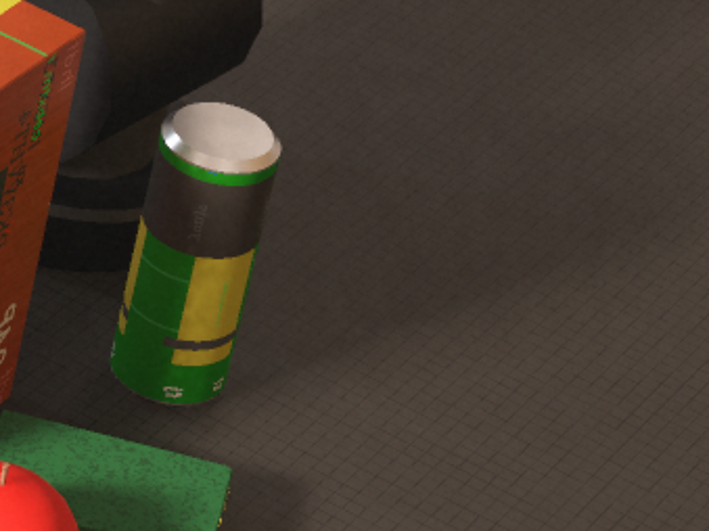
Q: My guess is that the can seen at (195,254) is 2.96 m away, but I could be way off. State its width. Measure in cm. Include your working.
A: Distance ≈ 216.6 cm
Edges: (137, 242), (252, 267)
Size in the image = √((252 − 137)² + (267 − 242)²) = 118 px
Focal length ≈ 4940 px
Actual size = distance × size in the image ÷ focal length = 216.6 × 118 ÷ 4940 = 5.2 cm
